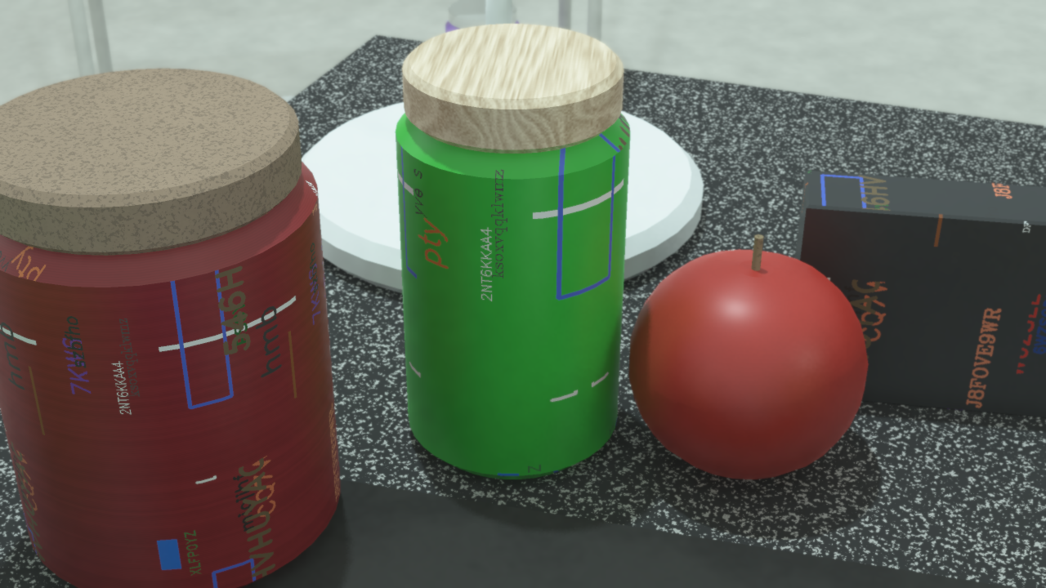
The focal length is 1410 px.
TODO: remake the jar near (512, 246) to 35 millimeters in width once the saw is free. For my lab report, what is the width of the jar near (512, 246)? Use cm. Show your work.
Distance ≈ 39.1 cm
Endpoints: (400, 251), (624, 251)
Size in the image = 624 - 400 = 224 px
Real size = distance · size in the image / focal length = 39.1 · 224 / 1410 = 6.2 cm
